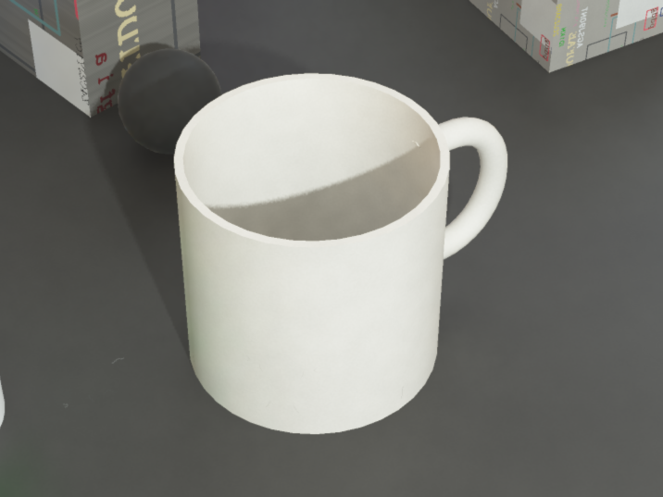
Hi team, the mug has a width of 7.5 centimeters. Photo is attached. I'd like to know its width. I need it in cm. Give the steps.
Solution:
Actual size = 7.5 cm (given)
Answer: 7.5 cm
